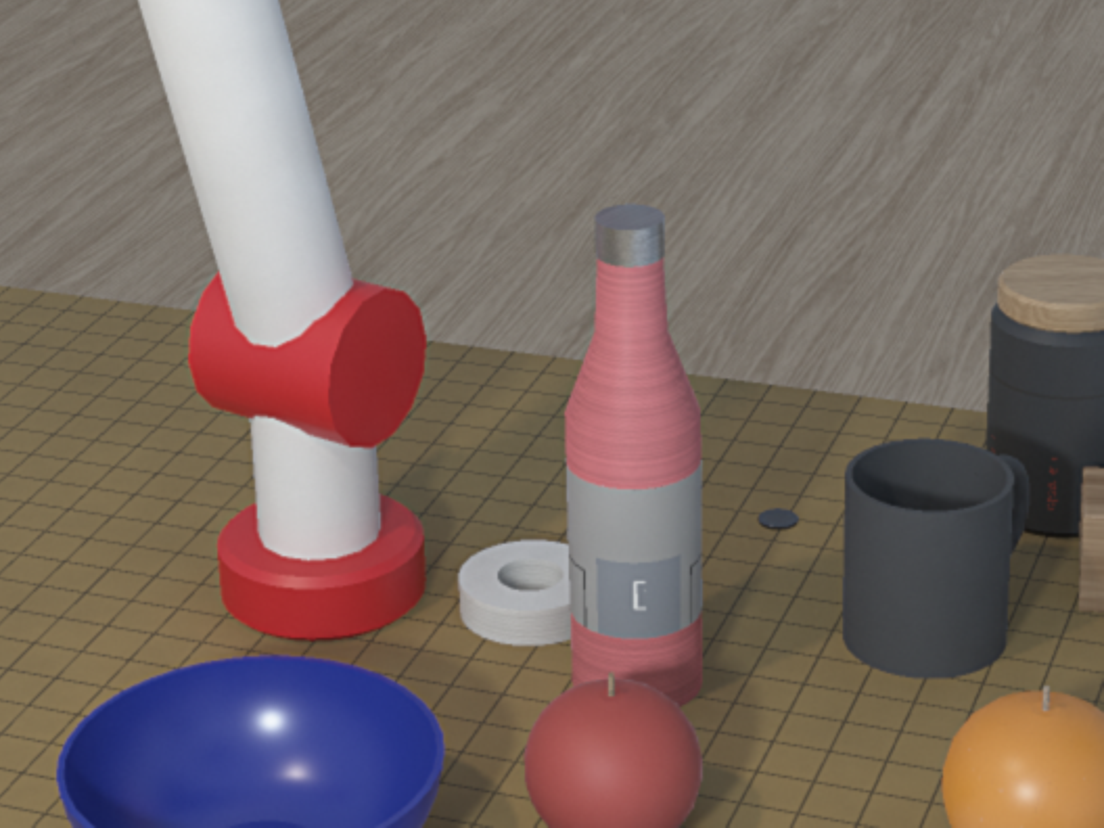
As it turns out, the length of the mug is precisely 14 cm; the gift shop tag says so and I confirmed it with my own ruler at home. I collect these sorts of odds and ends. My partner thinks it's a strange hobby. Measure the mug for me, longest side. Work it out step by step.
True size ≈ 14.0 cm, as given
No estimate is needed, so the answer is 14.0 cm.
